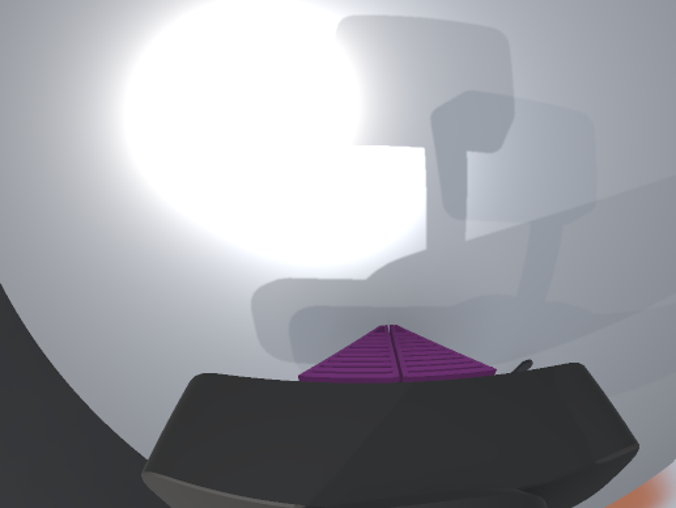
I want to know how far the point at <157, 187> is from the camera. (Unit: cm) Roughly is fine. 11
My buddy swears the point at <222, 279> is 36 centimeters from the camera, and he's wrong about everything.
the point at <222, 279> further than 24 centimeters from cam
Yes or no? no
